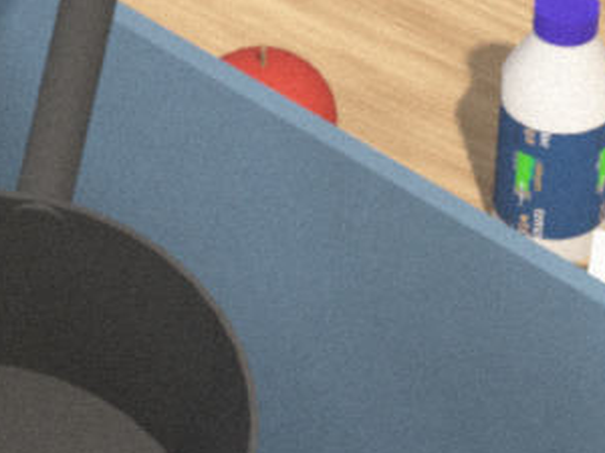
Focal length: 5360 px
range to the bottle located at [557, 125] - 244 cm
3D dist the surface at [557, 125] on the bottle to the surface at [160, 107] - 24 cm
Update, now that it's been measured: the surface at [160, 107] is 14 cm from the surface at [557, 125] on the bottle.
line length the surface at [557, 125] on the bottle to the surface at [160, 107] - 14 cm
